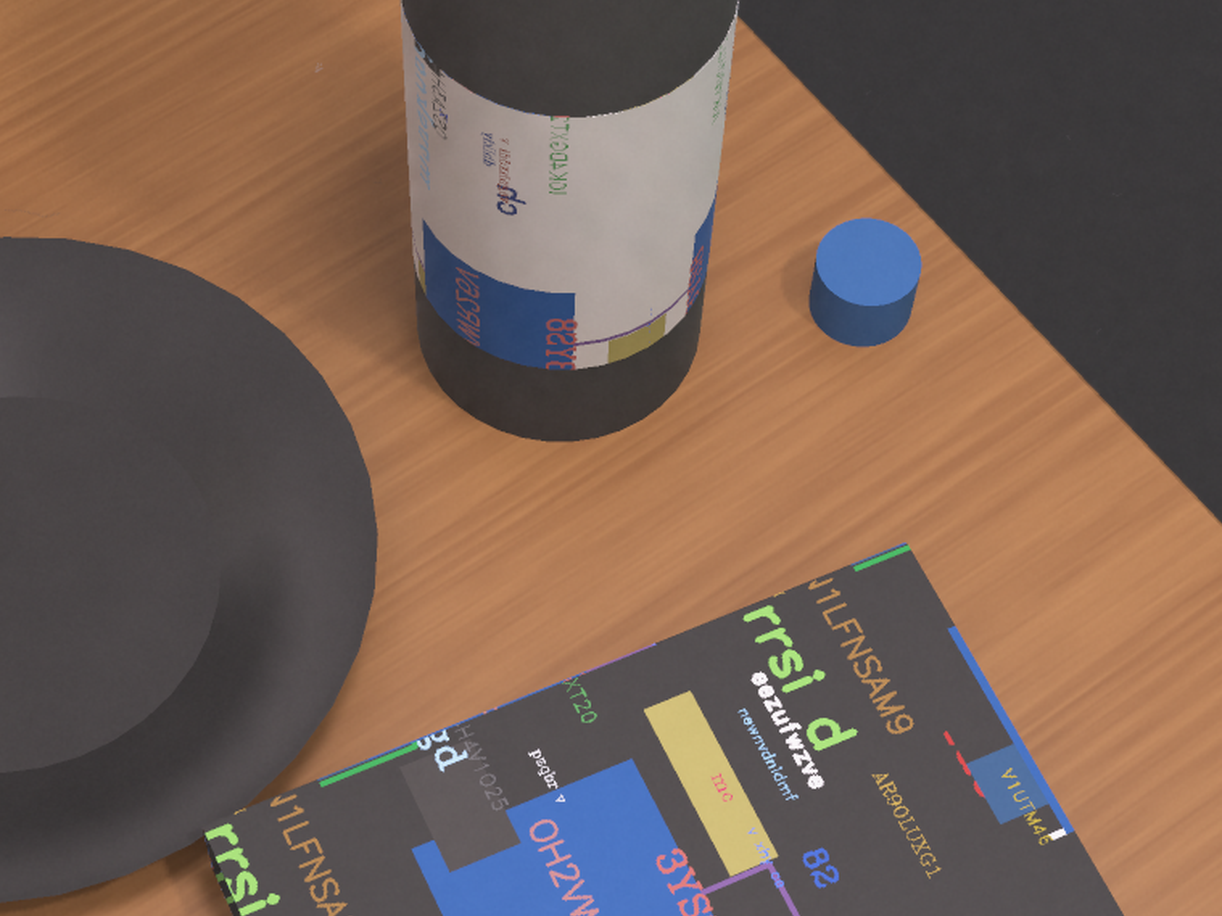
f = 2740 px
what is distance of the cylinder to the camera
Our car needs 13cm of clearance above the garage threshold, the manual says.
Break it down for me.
Real size ≈ 3.1 cm
Edge pixels: (813, 273), (914, 291)
Apparent size = √((914 - 813)² + (291 - 273)²) = 103 px
Depth = focal length · real size / apparent size = 2740 · 3.1 / 103 = 82.5 cm
